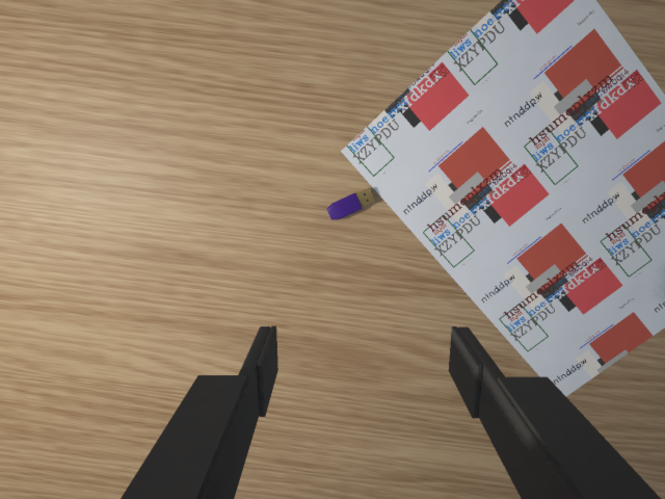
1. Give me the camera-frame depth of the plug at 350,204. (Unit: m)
The z-distance from the camera to the plug at 350,204 is 0.324 m.
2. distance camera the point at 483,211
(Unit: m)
Measured from the camera, the point at 483,211 is 0.328 m away.
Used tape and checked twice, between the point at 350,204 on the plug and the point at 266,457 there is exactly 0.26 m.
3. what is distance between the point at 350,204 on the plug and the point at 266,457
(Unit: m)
The 3D distance between the point at 350,204 on the plug and the point at 266,457 comes to 0.26 m.
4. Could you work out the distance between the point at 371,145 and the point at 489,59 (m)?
Between the point at 371,145 and the point at 489,59, the distance is 0.109 m.
